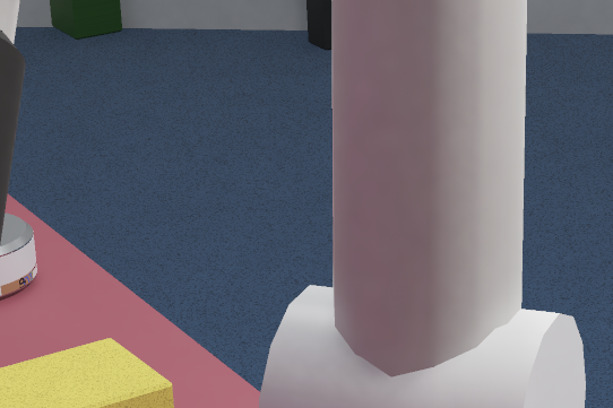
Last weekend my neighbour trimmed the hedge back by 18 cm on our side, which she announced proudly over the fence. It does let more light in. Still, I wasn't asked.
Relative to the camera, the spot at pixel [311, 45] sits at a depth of 399.7 cm.
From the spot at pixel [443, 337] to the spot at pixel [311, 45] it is 334.9 cm.
